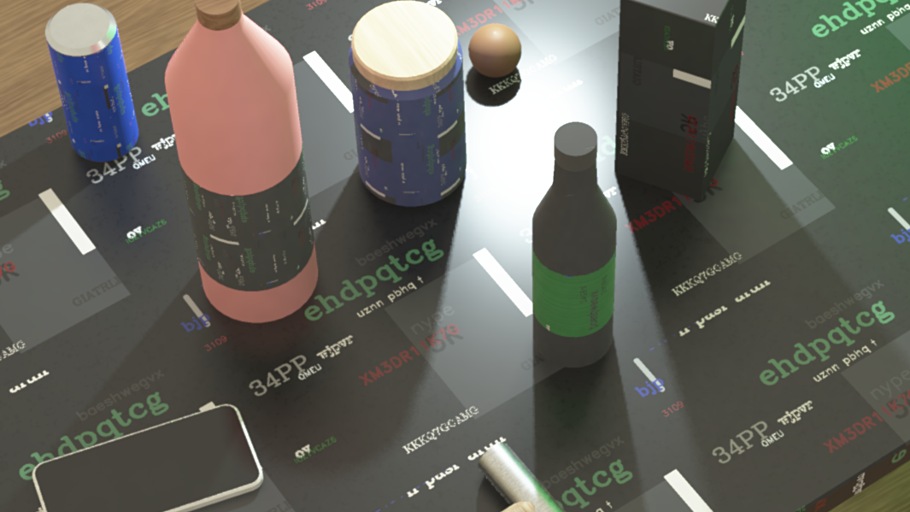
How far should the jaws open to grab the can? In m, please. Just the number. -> 0.05
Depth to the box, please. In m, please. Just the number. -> 1.88
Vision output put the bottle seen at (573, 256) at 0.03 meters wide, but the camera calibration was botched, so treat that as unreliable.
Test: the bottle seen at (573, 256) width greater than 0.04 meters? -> Yes
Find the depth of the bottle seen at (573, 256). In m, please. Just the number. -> 1.79
